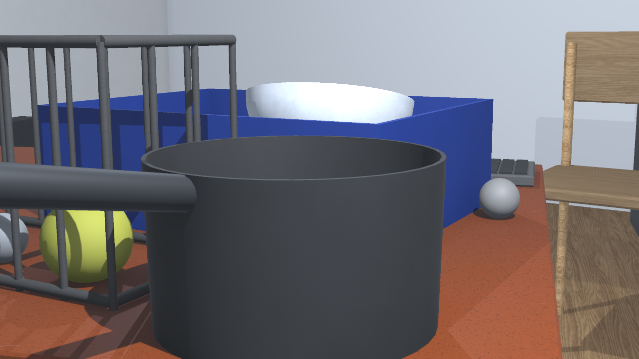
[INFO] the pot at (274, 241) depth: 45.6 centimeters.
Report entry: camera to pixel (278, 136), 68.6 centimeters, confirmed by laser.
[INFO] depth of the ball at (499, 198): 90.8 centimeters.
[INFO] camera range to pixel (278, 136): 68.6 centimeters.
